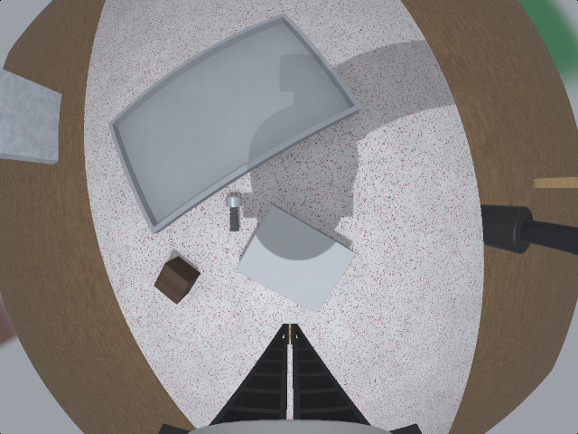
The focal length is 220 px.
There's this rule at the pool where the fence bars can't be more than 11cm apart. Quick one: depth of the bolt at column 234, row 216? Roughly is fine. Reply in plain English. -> The depth is 25cm.
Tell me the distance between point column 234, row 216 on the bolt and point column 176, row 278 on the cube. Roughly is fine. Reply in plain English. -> About 10cm.
